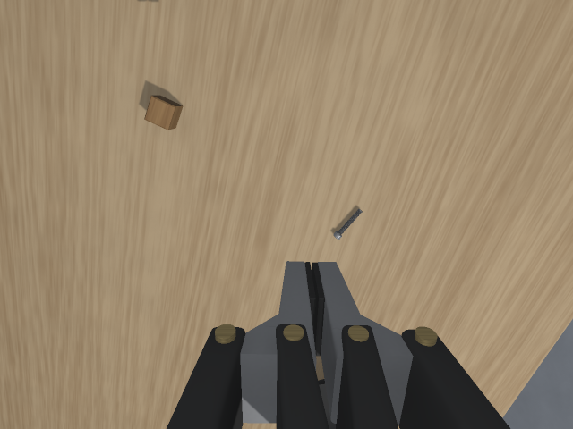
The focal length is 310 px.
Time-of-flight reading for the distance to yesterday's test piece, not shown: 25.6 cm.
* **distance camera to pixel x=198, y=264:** 38.8 cm
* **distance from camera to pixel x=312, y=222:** 36.3 cm
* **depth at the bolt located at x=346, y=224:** 35.6 cm
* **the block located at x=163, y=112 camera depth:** 30.1 cm
